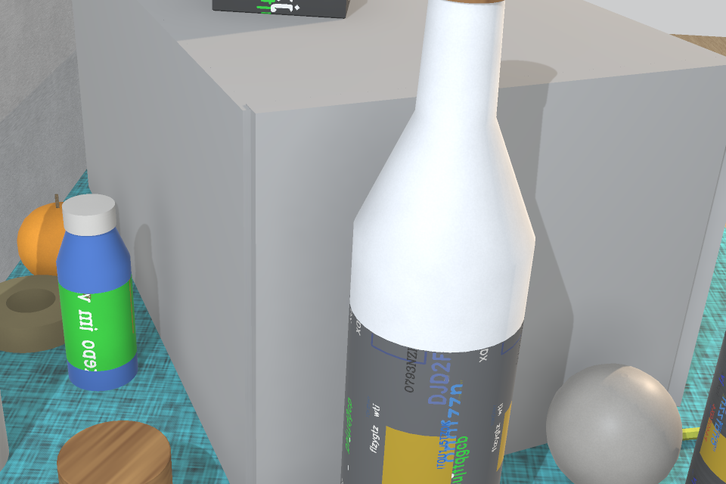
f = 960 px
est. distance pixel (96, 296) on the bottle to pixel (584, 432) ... 11.3 inches
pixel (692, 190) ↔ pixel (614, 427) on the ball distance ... 5.5 inches
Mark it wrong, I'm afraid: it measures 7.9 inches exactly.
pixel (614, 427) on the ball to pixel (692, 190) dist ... 7.9 inches
